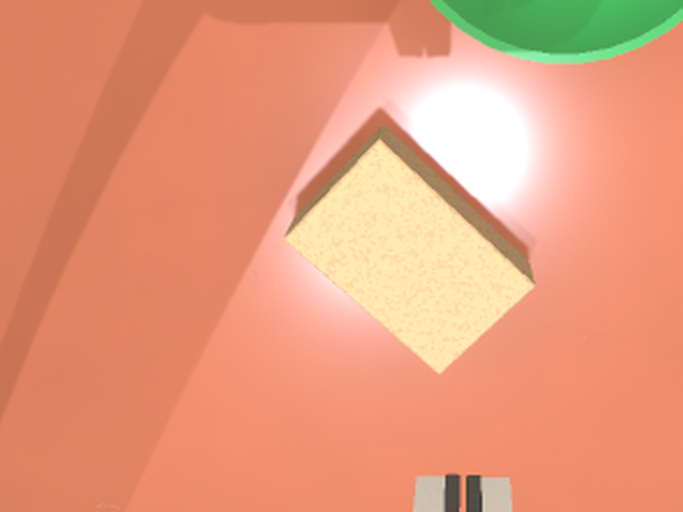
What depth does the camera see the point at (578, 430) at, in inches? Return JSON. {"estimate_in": 13.7}
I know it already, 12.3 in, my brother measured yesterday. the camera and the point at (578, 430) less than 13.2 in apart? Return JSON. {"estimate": true}
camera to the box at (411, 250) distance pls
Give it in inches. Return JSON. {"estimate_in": 10.7}
